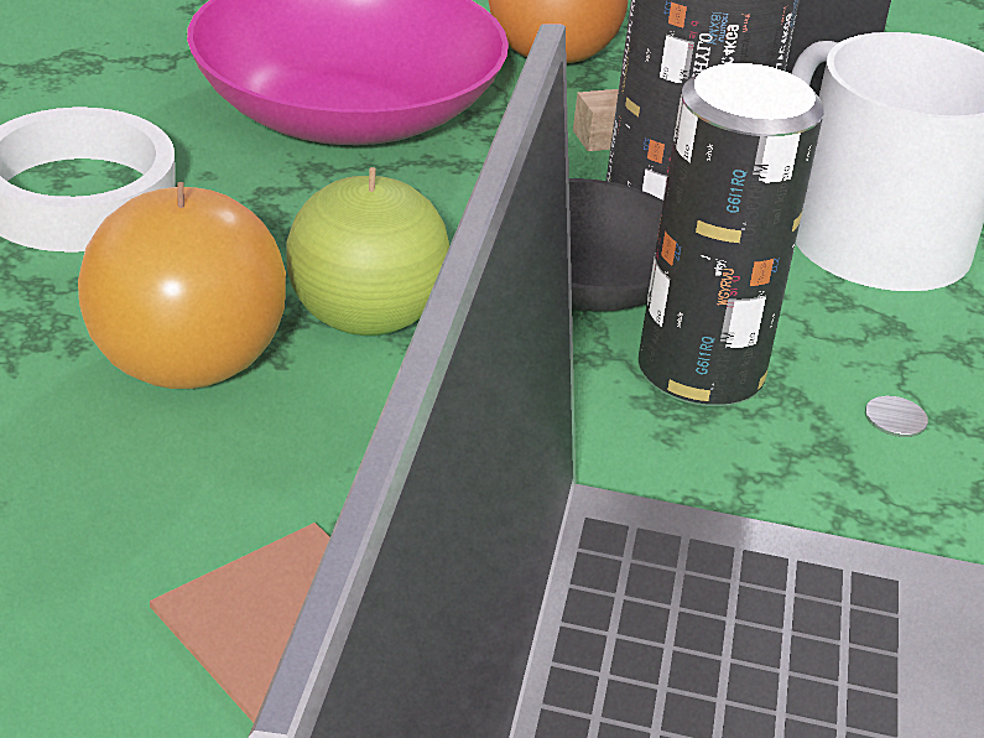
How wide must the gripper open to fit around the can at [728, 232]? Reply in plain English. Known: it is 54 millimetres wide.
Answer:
The can at [728, 232] measures 54 millimetres across.
